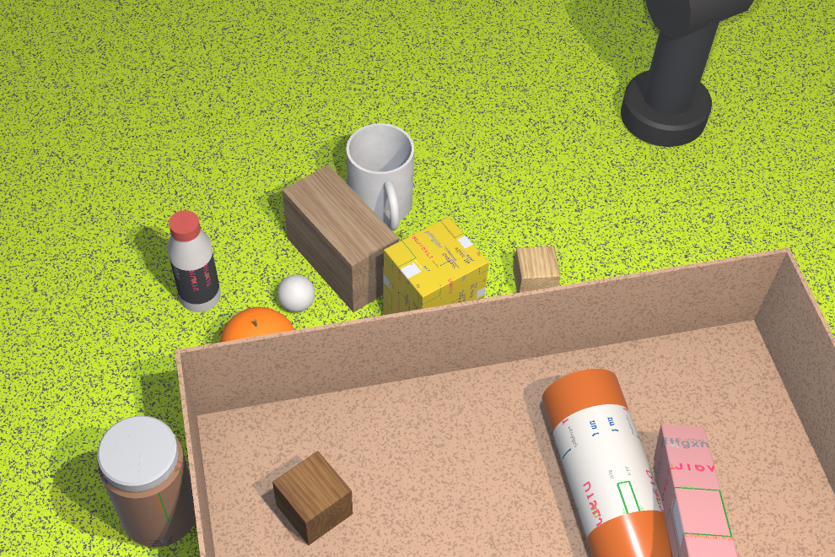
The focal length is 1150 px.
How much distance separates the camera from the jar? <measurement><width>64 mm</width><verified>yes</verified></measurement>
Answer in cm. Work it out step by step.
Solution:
Physical size = 6.4 cm (from the question)
Opposite edges: (108, 494), (187, 468)
Size in pixels = sqrt((187 - 108)^2 + (494 - 468)^2) = 83 px
Depth = focal length * physical size / size in pixels = 1150 * 6.4 / 83 = 88.7 cm
